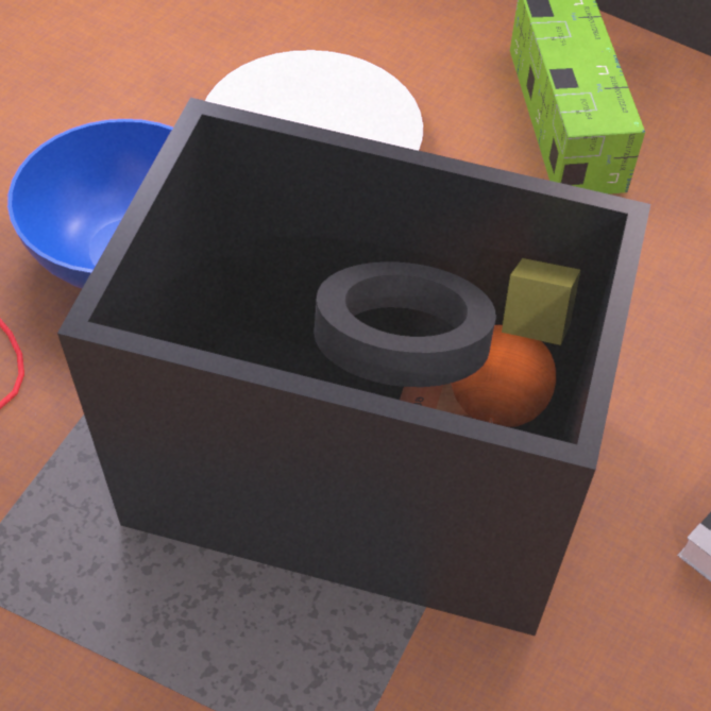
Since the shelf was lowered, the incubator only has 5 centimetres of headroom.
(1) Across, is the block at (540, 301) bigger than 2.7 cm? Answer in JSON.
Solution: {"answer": true}
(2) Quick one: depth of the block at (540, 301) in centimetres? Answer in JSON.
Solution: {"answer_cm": 71.4}
